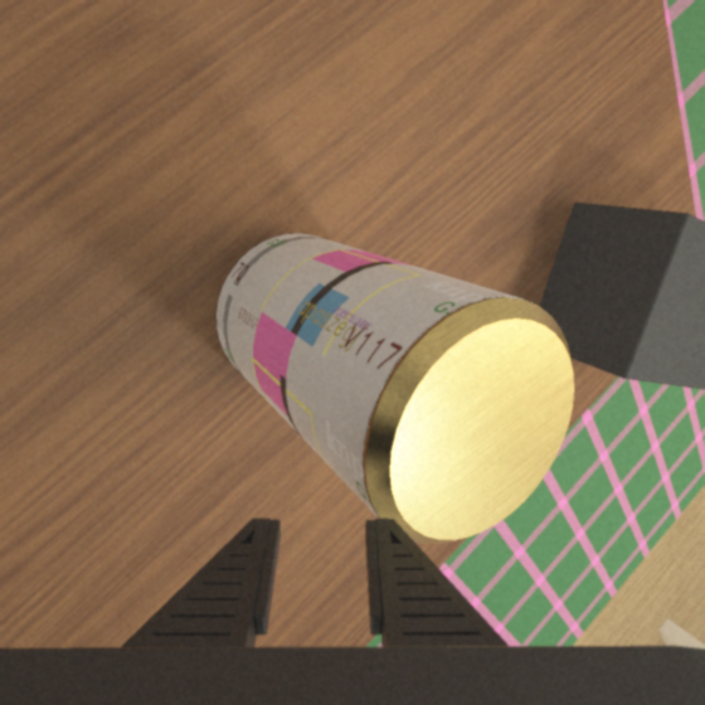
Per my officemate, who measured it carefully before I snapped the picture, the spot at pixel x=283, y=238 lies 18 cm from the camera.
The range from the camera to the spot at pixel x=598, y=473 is 35 cm.
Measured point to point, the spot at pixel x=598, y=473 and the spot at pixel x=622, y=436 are 3 cm apart.
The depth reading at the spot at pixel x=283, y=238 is 18 cm.
